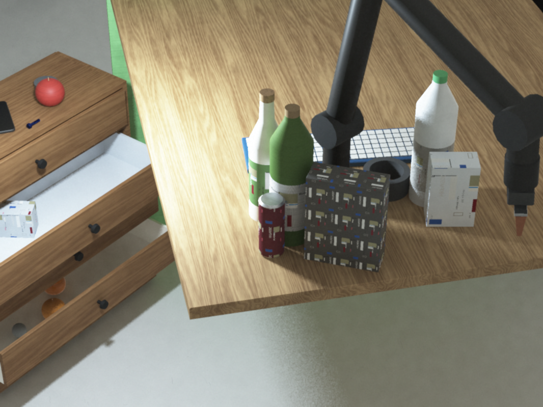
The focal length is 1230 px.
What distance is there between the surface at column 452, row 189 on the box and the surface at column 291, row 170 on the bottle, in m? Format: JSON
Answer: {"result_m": 0.4}
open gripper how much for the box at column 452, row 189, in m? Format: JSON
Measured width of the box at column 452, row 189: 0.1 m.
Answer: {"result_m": 0.1}
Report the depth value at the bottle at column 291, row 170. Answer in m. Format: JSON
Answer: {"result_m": 2.2}
